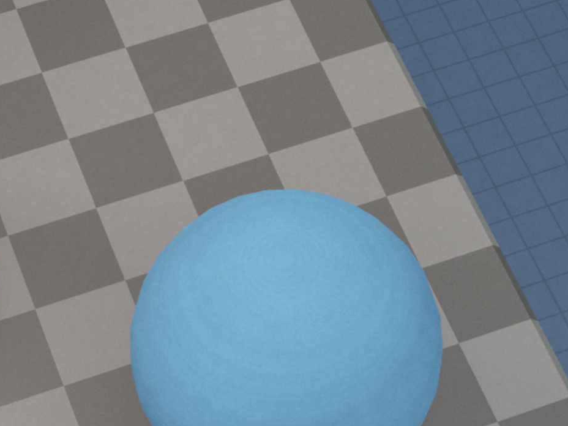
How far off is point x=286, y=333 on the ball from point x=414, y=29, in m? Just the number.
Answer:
0.972
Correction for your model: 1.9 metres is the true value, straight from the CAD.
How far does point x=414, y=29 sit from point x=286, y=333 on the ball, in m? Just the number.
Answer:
1.9
